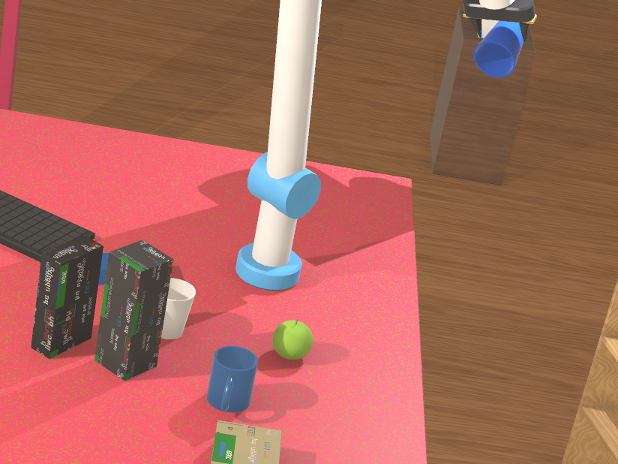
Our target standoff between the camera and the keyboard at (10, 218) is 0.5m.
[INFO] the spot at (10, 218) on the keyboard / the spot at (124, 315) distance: 0.5m
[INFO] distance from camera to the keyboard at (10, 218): 2.9m
